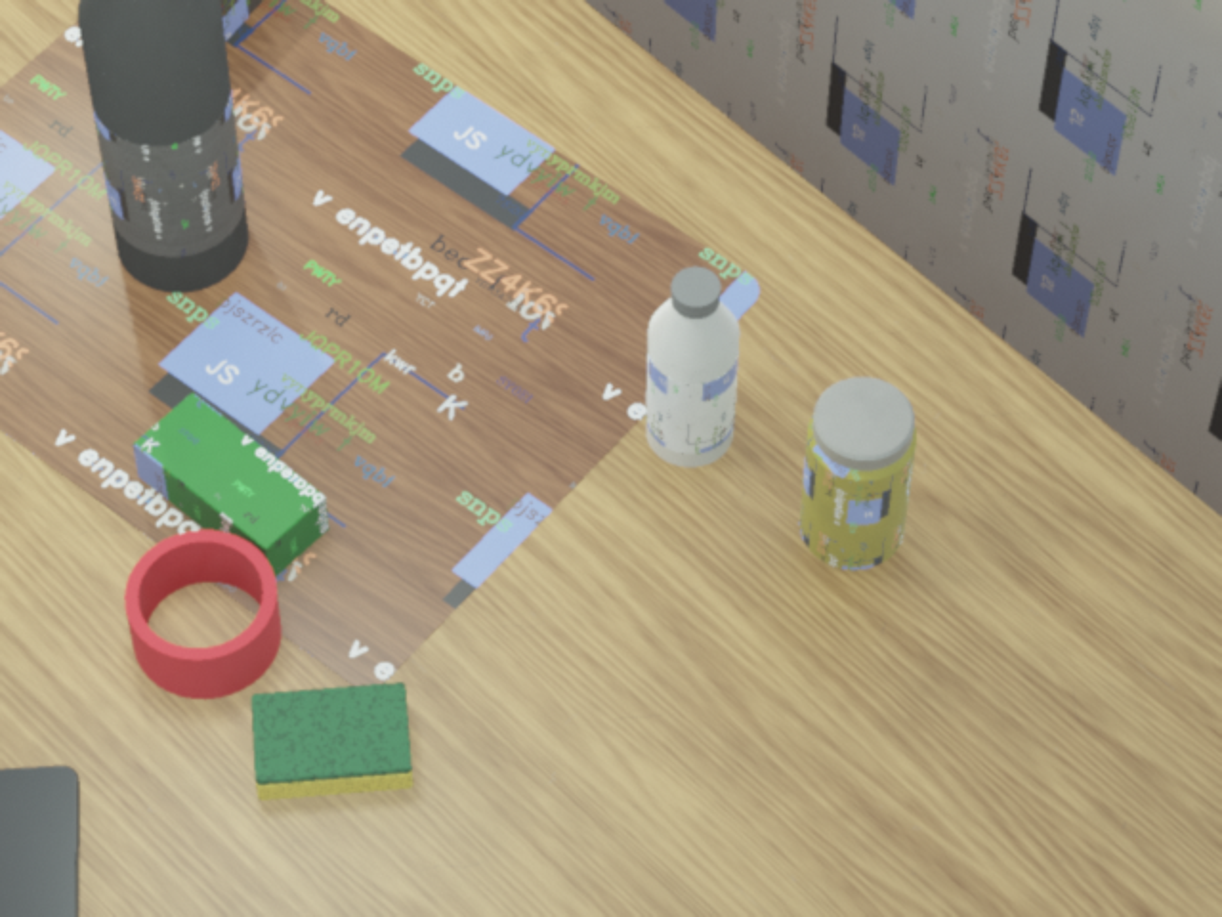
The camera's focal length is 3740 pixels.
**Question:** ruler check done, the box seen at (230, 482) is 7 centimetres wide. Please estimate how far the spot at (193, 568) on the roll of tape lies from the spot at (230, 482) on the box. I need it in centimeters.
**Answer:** 7

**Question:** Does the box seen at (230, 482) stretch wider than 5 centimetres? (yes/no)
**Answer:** Yes.

